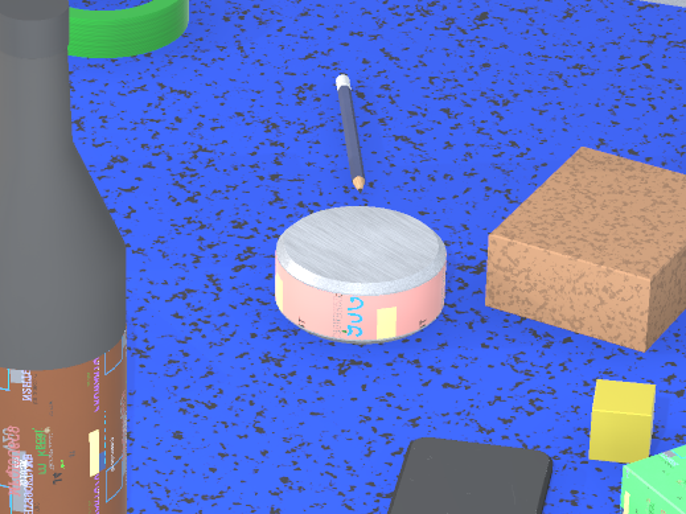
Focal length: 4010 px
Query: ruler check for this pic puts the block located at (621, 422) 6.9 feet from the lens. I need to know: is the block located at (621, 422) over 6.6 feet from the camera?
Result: Yes.
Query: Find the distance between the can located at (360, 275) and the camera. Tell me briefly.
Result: It's 7.2 feet away.
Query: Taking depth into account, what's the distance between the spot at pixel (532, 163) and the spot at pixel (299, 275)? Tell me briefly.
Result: Straight line: 0.8 feet.
